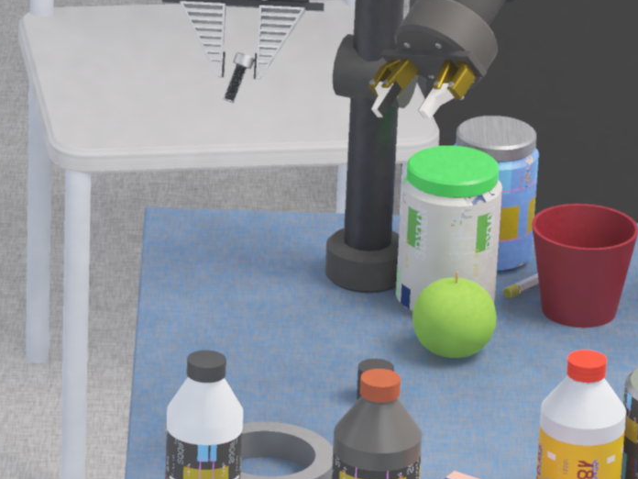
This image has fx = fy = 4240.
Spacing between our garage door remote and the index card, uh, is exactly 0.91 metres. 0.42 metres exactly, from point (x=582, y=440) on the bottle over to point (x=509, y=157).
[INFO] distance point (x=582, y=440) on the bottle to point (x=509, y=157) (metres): 0.42
